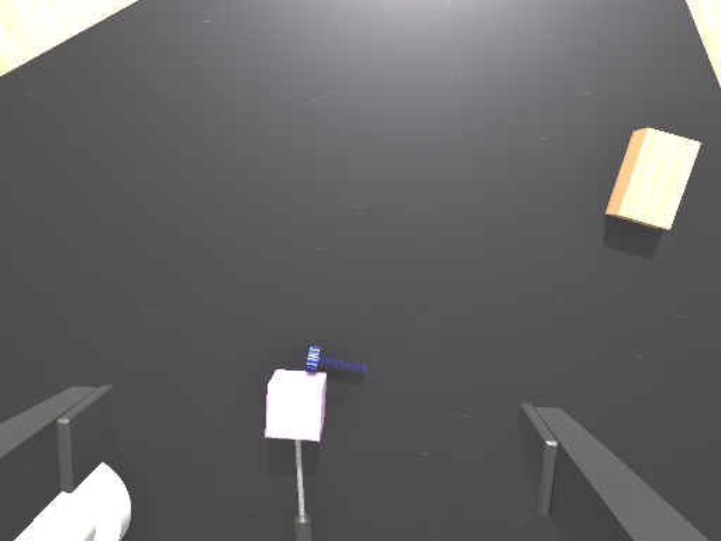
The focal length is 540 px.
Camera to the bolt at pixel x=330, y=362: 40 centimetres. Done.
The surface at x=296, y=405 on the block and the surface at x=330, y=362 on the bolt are 4.1 centimetres apart.
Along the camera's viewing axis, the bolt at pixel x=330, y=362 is 40 centimetres out.
